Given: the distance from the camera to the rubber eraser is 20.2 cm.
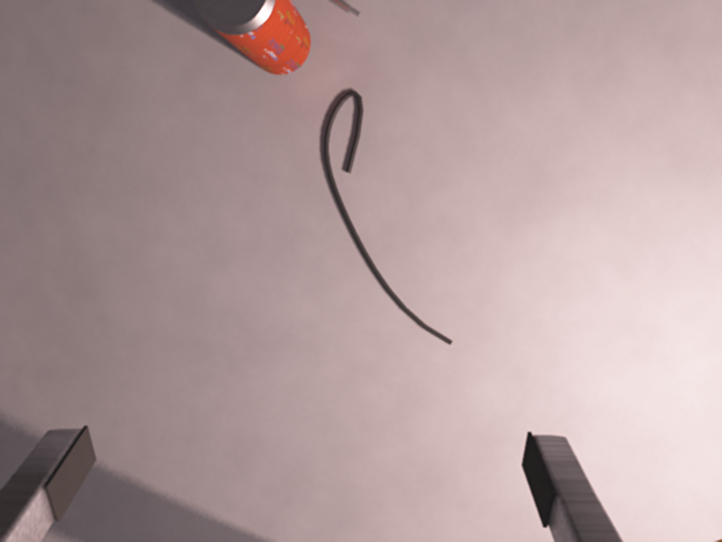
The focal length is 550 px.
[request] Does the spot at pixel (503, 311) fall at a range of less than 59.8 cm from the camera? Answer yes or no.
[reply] Yes
